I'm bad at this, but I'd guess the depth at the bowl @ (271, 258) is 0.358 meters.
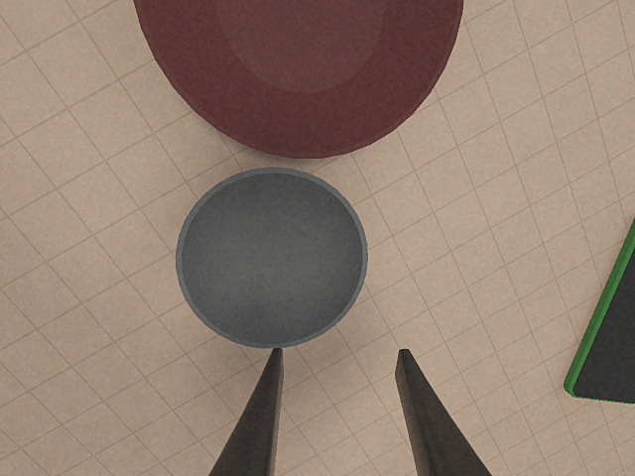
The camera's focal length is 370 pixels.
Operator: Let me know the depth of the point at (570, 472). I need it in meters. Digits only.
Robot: 0.315
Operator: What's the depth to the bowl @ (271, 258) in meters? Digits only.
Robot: 0.222
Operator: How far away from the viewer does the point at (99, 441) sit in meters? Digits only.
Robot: 0.241
